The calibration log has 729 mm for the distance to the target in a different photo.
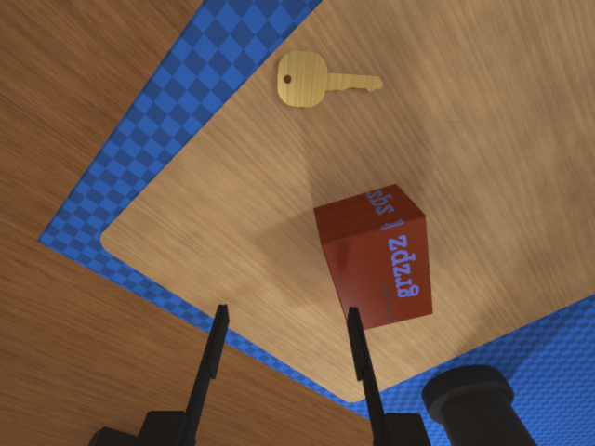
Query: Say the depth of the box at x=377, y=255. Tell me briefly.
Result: Roughly 147 mm from the viewpoint.
